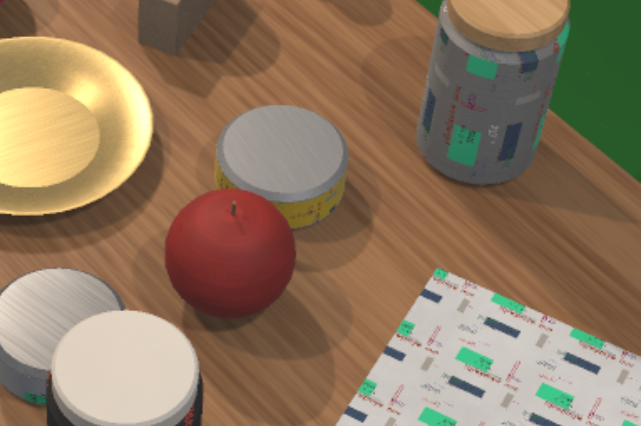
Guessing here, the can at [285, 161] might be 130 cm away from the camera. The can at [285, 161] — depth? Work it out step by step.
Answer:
Real size ≈ 8.7 cm
Edge pixels: (223, 129), (342, 190)
Apparent size = √((342 − 223)² + (190 − 129)²) = 134 px
Focal length ≈ 1840 px
Depth = focal length × real size / apparent size = 1840 × 8.7 / 134 = 119.5 cm
